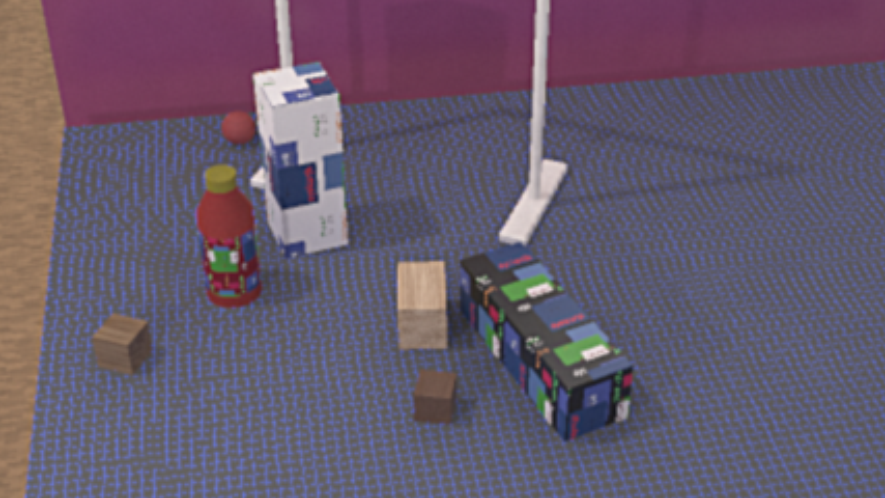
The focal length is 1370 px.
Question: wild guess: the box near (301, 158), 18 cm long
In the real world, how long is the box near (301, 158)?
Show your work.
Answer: Distance from the camera ≈ 143.3 cm
Edge pixels: (294, 67), (312, 251)
Size in the image = sqrt((312 - 294)^2 + (251 - 67)^2) = 185 px
Actual size = distance from the camera * size in the image / focal length = 143.3 * 185 / 1370 = 19.4 cm
